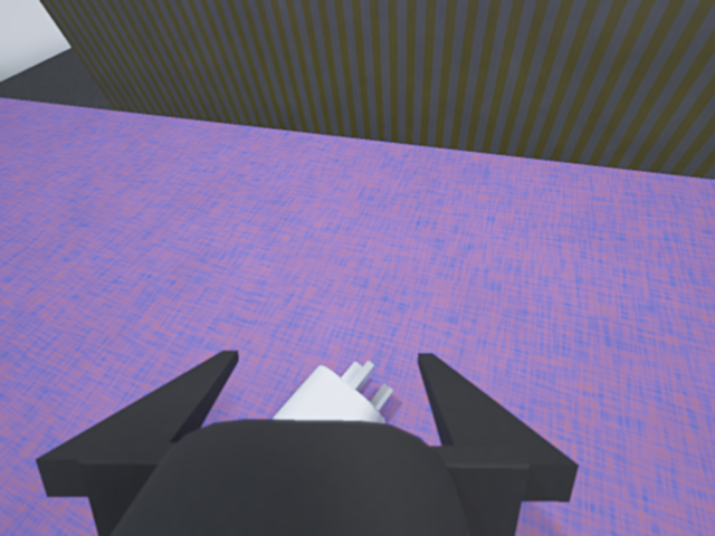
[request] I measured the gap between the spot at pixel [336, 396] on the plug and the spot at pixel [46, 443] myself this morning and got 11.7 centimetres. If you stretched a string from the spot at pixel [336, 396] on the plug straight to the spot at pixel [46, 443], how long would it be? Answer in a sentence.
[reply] The answer is 11.7 centimetres.
